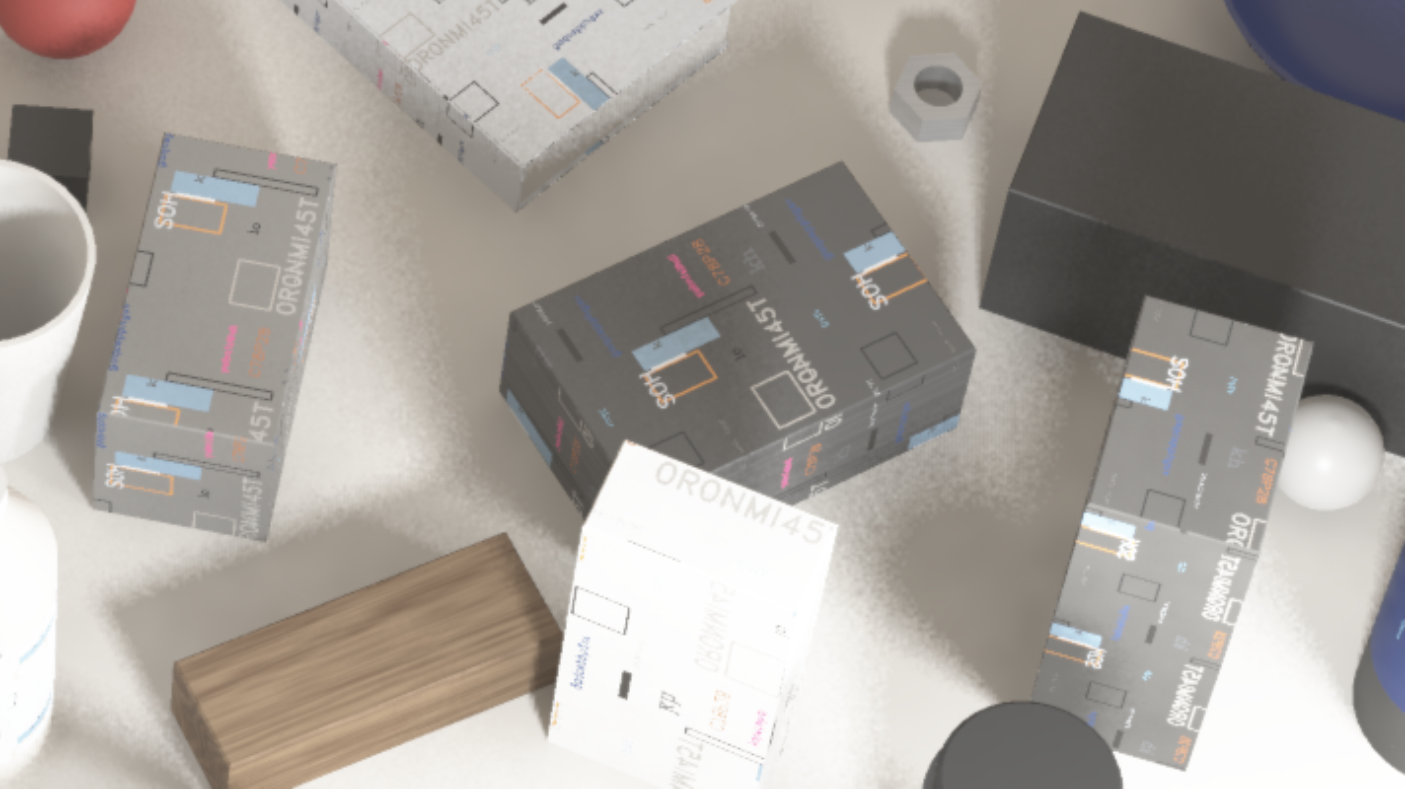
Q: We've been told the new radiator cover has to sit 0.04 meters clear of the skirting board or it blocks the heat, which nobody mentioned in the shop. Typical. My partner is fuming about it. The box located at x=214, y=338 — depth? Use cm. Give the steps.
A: Physical size ~ 15.2 cm
Endpoints: (171, 524), (254, 148)
Size in the image = sqrt((254 - 171)**2 + (524 - 148)**2) = 385 px
Focal length ~ 6600 px
Distance from the camera = focal length * physical size / size in the image = 6600 * 15.2 / 385 = 260.6 cm
